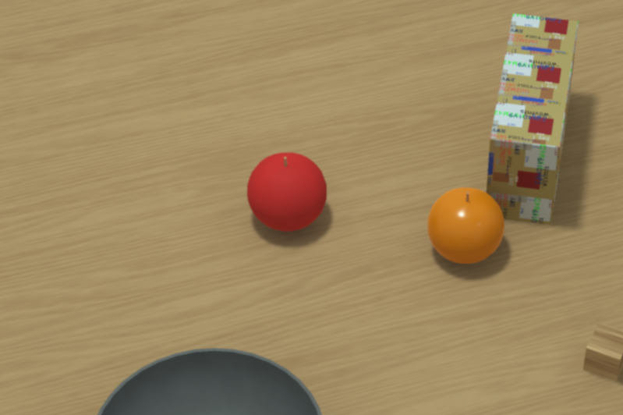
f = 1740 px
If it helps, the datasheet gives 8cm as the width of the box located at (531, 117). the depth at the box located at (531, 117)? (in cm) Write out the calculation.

Actual size = 8.0 cm, as given
Opposite edges: (494, 113), (565, 123)
Apparent size = √((565 - 494)² + (123 - 113)²) = 72 px
Distance from the camera = focal length · actual size / apparent size = 1740 · 8.0 / 72 = 193.3 cm
